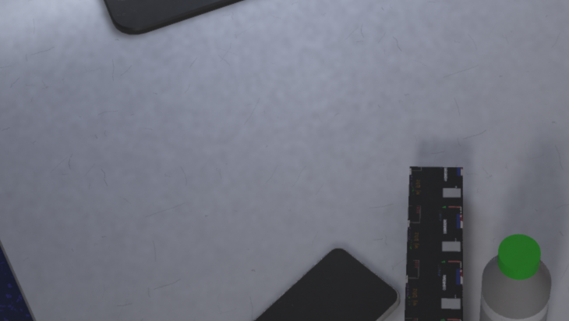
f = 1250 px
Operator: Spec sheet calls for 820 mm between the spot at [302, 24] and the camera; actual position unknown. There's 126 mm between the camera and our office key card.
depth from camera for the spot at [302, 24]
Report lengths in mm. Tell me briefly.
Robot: The camera is 1198 mm from the spot at [302, 24].
